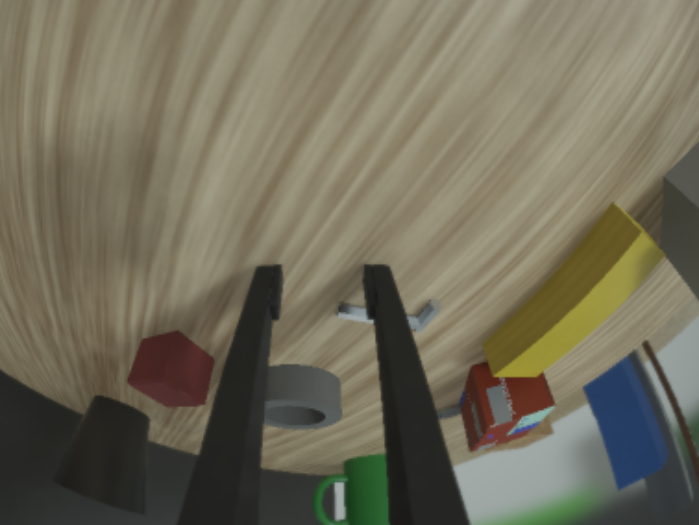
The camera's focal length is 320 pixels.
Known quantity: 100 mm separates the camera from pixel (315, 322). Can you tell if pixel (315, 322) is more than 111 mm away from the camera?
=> no
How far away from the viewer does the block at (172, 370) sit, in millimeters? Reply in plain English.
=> The depth is 92 mm.
